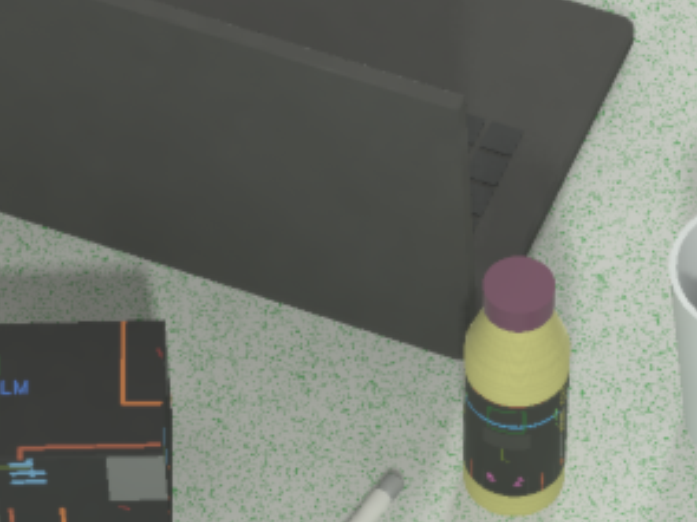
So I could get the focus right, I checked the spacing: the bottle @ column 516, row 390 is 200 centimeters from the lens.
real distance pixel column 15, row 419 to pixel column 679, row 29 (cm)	46
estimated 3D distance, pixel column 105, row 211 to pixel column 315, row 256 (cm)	12
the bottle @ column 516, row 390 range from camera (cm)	200
